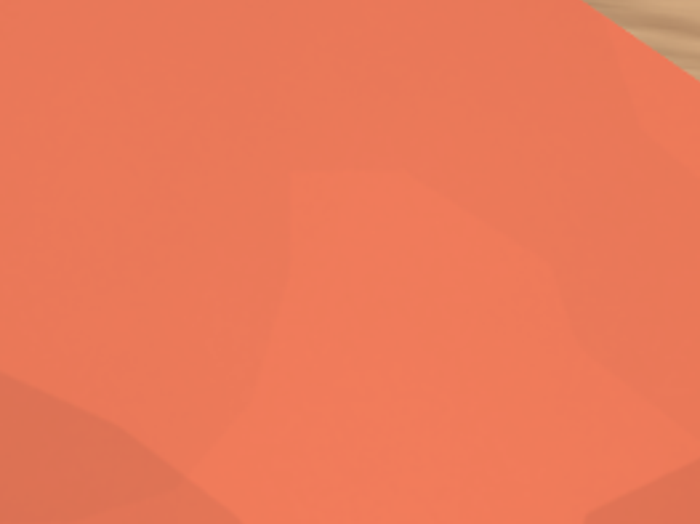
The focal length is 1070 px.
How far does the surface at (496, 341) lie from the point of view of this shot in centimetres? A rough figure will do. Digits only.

9

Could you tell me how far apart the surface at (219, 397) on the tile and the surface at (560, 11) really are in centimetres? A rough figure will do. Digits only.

4

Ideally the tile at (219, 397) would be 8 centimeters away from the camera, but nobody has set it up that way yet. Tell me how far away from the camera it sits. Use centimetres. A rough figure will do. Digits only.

9

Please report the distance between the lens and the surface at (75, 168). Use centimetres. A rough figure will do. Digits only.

9

